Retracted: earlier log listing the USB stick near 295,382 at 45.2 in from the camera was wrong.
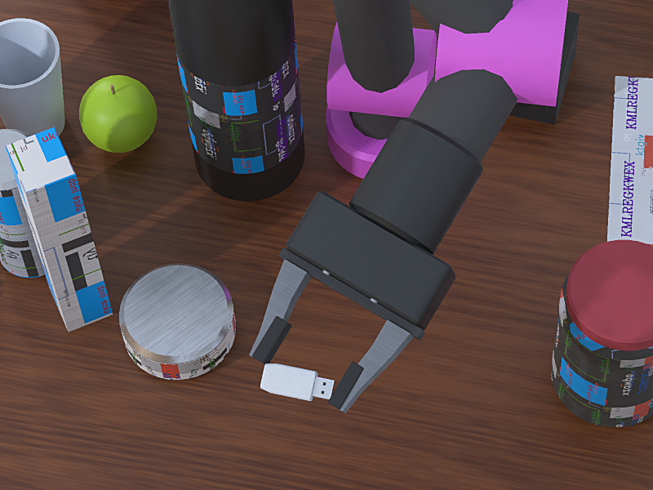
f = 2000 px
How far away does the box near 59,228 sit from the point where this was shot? about 54.9 in
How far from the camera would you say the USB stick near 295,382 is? about 47.6 in
